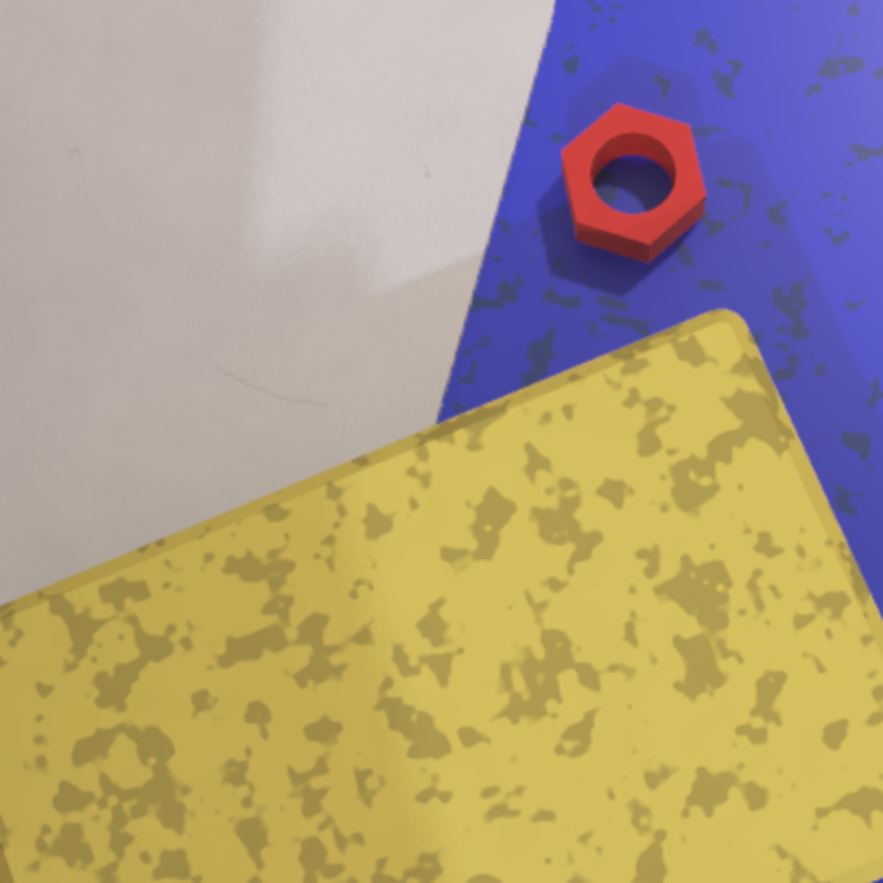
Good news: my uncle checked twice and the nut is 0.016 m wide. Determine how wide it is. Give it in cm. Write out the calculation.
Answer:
Actual span ≈ 1.6 cm (given)
No estimate is needed, so the answer is 1.6 cm.
